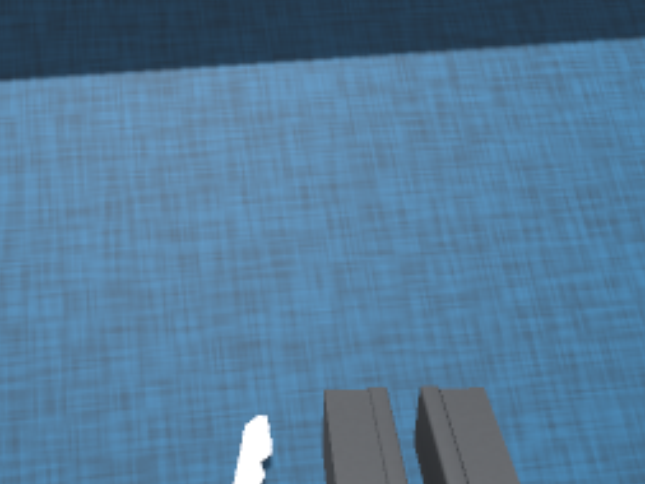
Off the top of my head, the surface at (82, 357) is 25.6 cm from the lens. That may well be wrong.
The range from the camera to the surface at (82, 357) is 20.5 cm.
